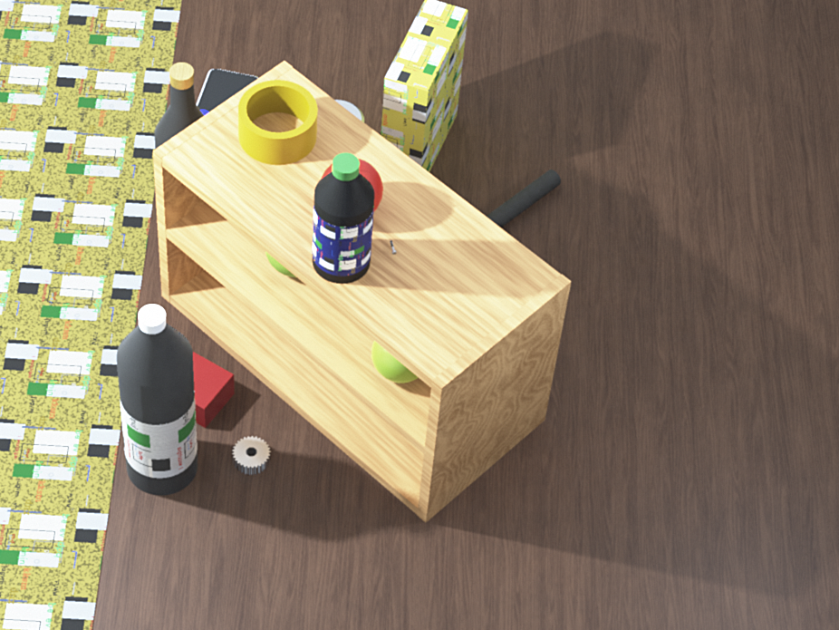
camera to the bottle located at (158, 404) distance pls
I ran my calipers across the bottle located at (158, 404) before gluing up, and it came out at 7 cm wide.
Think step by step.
Real span ≈ 7.0 cm (given)
Edge pixels: (120, 402), (194, 397)
Span in pixels = √((194 - 120)² + (402 - 397)²) = 74 px
Focal length ≈ 2130 px
Depth = focal length · real span / span in pixels = 2130 · 7.0 / 74 = 201.5 cm
